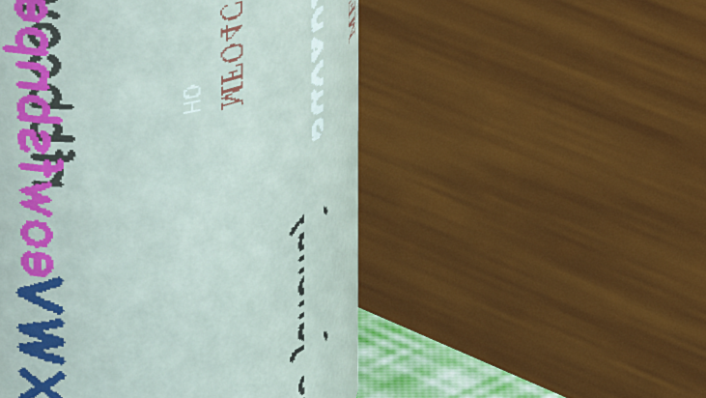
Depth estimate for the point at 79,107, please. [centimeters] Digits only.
69.4
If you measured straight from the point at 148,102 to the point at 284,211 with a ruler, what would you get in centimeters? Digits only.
2.8
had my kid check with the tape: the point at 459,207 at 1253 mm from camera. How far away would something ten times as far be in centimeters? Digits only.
1253
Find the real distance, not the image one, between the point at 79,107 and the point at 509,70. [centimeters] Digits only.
53.8
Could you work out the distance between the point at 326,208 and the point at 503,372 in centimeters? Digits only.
12.7
